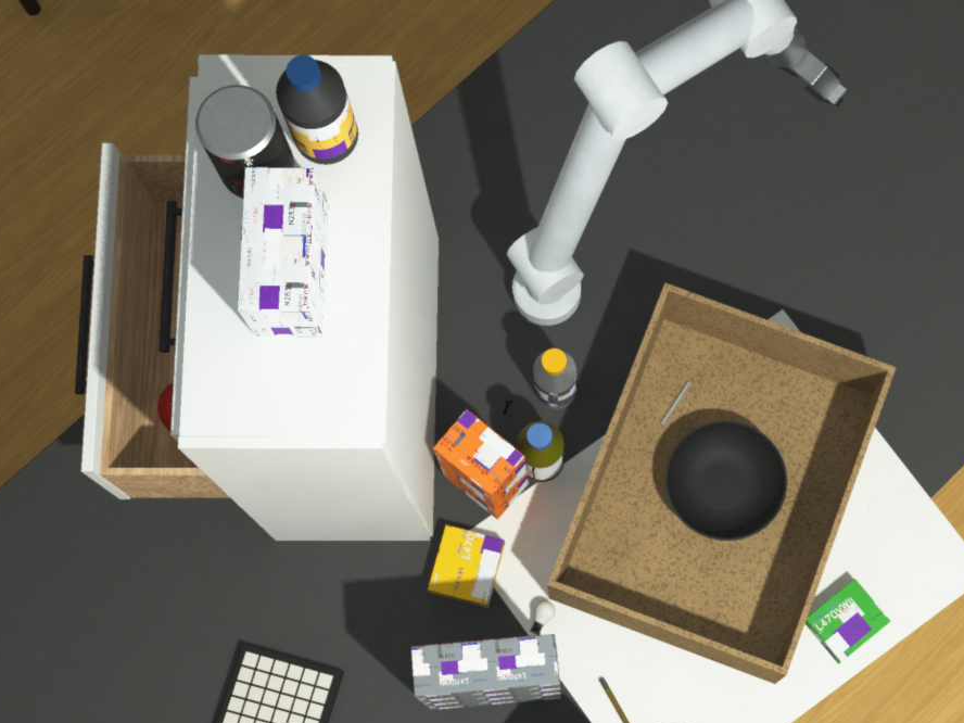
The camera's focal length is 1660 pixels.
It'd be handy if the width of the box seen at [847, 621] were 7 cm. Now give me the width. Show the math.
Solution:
Distance ≈ 204.5 cm
Opposite edges: (821, 642), (872, 600)
Span in pixels = √((872 − 821)² + (642 − 600)²) = 66 px
True span = distance × span in pixels / focal length = 204.5 × 66 / 1660 = 8.1 cm
